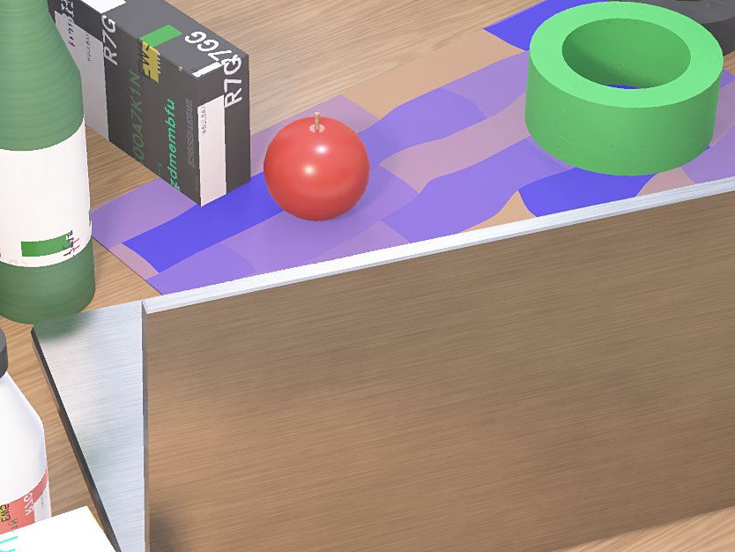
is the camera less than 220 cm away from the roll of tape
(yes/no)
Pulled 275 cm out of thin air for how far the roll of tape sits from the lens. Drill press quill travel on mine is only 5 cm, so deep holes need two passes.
Yes
